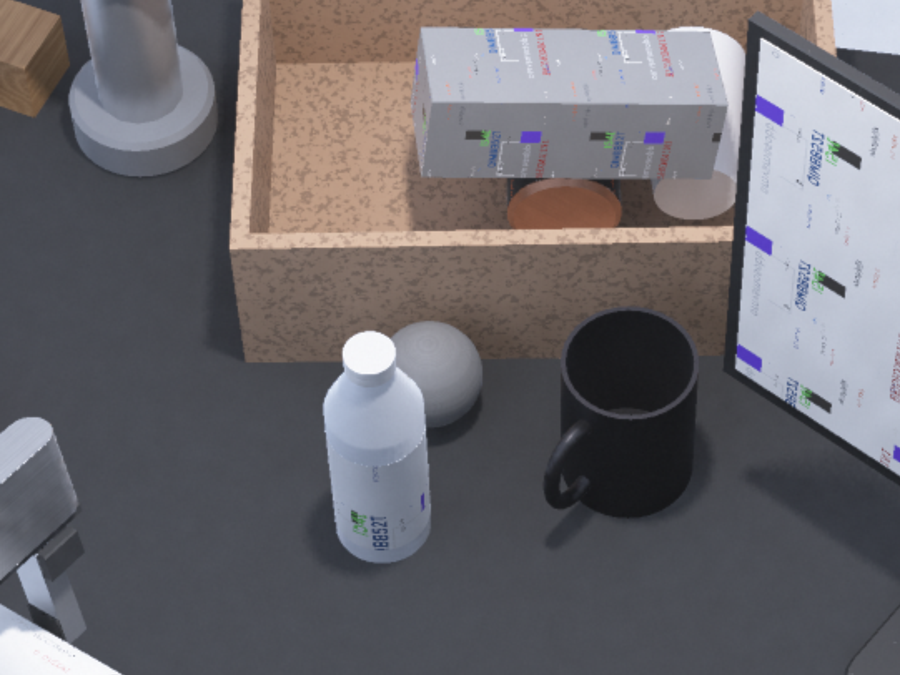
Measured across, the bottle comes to 0.06 m.
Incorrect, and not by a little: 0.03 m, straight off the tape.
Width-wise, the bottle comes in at 0.03 m.
